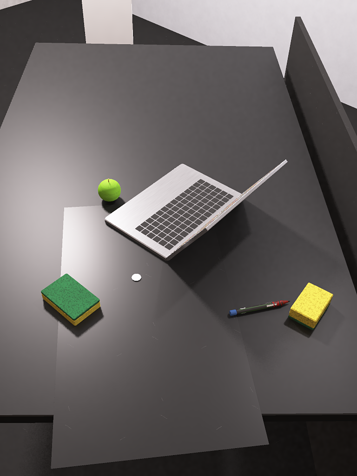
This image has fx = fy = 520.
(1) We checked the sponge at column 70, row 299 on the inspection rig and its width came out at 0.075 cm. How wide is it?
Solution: It looks closer to 0.075m, so I'd double-check that 0.075 cm.
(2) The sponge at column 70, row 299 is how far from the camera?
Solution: The camera is 1.094m from the sponge at column 70, row 299.
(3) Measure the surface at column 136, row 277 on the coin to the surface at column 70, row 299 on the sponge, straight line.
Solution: Approximately 0.158m.
